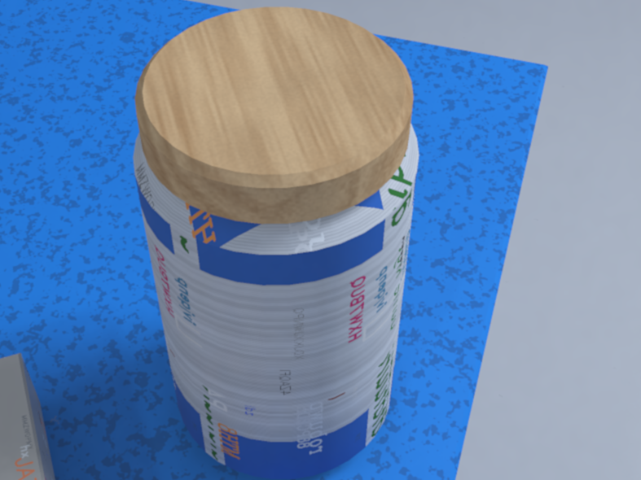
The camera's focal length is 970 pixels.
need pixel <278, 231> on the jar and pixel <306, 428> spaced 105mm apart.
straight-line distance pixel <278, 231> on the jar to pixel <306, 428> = 79mm
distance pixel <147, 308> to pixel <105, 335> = 18mm
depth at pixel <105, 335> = 333mm
